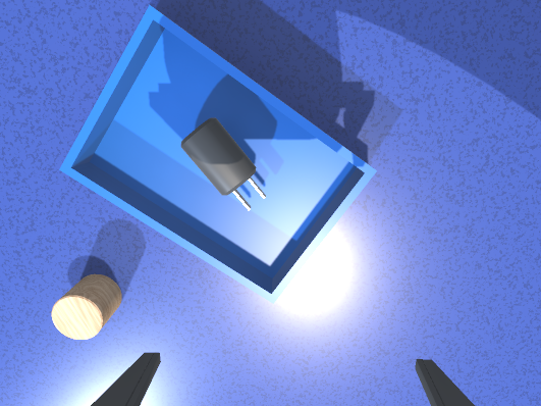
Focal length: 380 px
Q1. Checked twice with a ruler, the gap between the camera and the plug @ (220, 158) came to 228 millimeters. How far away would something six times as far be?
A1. 1368 millimeters

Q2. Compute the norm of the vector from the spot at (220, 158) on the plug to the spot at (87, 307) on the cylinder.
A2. 134 millimeters

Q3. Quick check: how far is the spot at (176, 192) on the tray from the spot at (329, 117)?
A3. 115 millimeters

